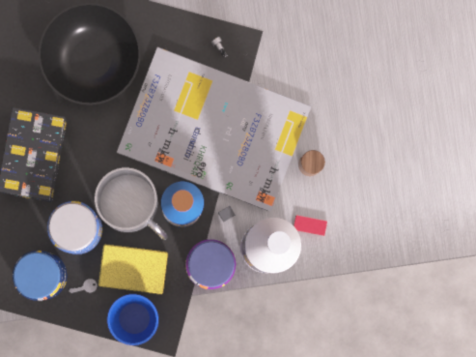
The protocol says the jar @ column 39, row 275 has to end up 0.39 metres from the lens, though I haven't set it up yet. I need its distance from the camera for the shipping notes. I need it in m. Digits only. 2.18
